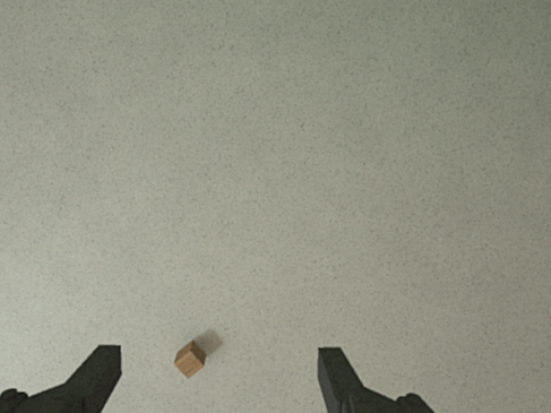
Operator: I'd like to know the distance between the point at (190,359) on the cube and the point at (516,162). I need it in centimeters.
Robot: 36 centimeters
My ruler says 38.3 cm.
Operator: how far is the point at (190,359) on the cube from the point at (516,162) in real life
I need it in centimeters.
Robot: 38.3 centimeters
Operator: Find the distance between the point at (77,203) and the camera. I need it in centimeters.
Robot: 39.8 centimeters
